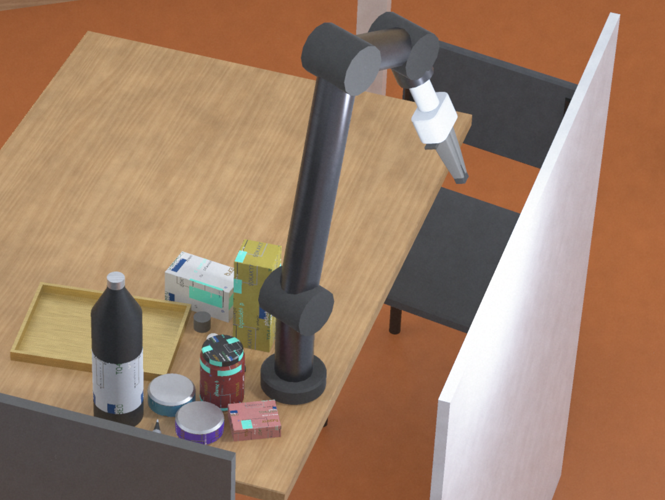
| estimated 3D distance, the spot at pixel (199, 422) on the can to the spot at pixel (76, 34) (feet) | 9.4 |
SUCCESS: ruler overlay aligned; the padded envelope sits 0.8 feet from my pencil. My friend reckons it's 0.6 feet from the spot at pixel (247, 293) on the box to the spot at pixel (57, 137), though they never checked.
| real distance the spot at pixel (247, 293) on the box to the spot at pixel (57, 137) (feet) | 2.5 |
